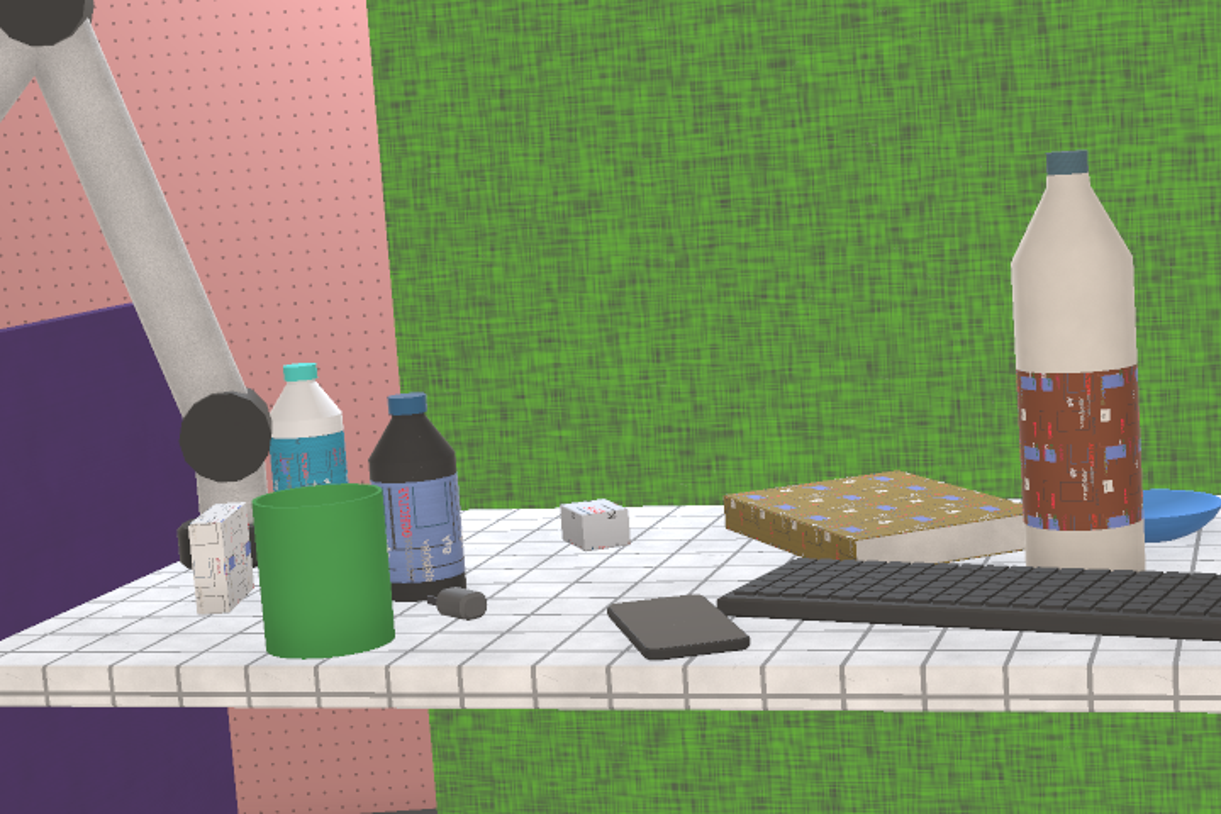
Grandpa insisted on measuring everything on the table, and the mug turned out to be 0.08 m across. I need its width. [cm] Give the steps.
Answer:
Actual size = 8.0 cm (as stated)
So the width is 8.0 cm.
